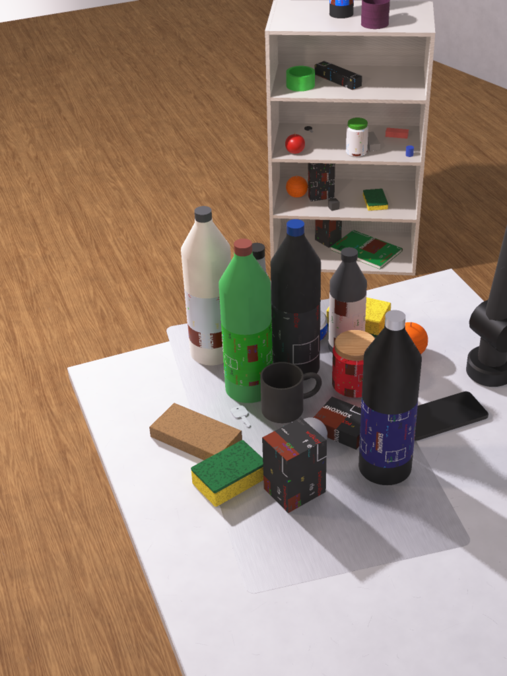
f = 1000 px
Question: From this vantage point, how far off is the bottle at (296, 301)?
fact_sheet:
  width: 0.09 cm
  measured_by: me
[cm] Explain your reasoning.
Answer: 0.09 cm can't be right, so I'll go by the picture.
Physical size ≈ 8.6 cm
Edges: (271, 296), (320, 296)
Size in pixels = 320 - 271 = 49 px
Distance from the camera = focal length × physical size / size in pixels = 1000 × 8.6 / 49 = 175.5 cm
